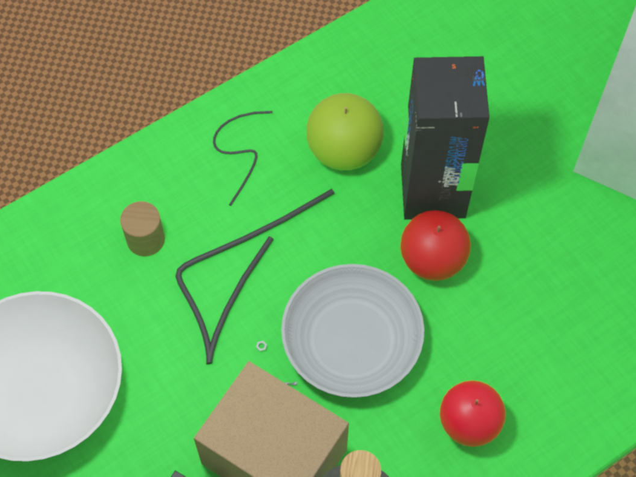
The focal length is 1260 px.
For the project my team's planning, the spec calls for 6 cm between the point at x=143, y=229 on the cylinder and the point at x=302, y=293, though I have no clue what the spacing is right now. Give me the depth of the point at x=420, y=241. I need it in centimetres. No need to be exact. Around 127 cm
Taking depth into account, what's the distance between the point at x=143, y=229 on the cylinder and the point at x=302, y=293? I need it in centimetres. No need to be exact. Around 18 cm
